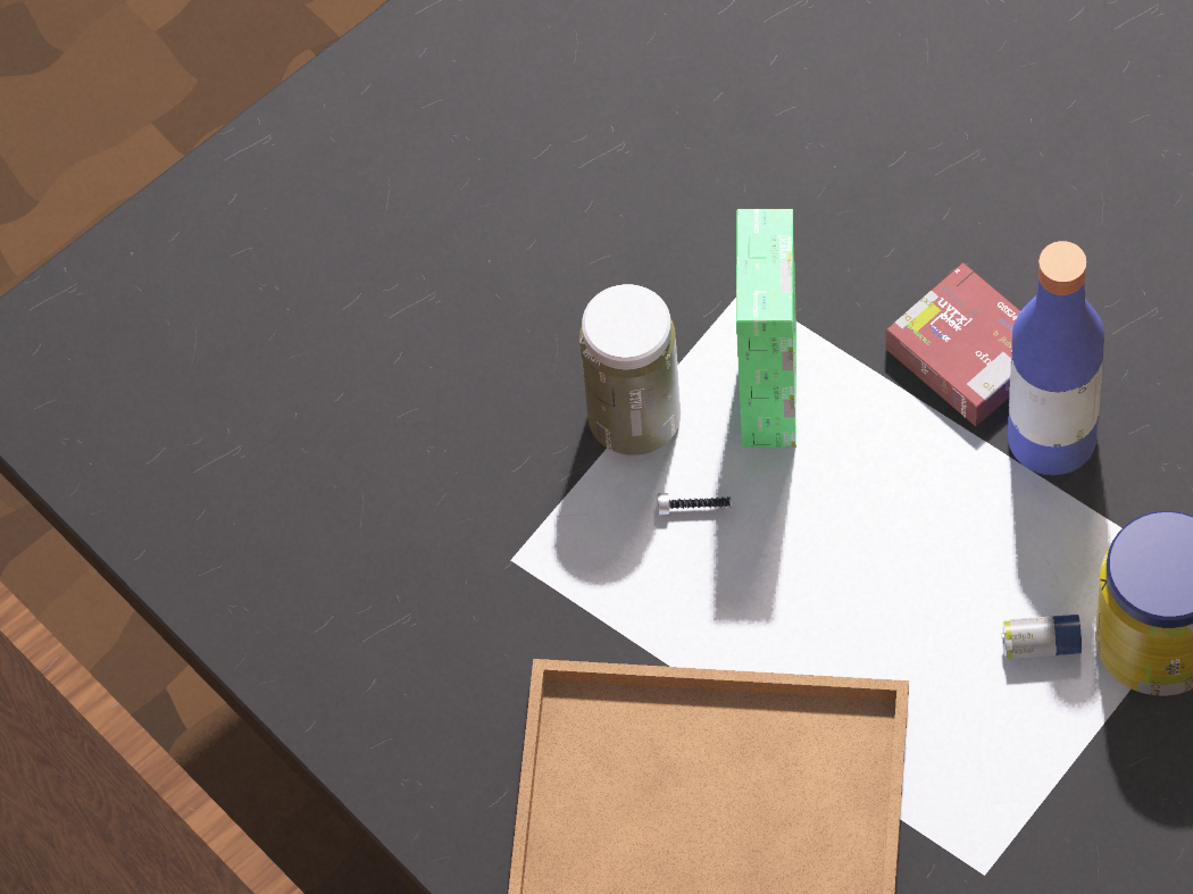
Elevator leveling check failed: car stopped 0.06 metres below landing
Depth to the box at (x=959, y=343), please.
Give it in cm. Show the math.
Physical size ~ 8.4 cm
Edges: (919, 300), (1009, 378)
Apparent size = sqrt((1009 - 919)**2 + (378 - 300)**2) = 119 px
Focal length ~ 5200 px
Depth = focal length * physical size / apparent size = 5200 * 8.4 / 119 = 367.1 cm
